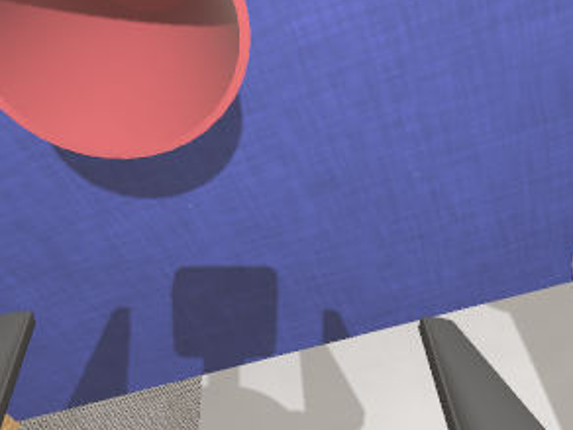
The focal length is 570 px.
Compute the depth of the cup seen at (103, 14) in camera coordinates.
0.224 m

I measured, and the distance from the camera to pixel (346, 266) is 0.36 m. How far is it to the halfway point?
0.18 m

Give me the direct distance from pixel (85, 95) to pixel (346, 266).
0.212 m

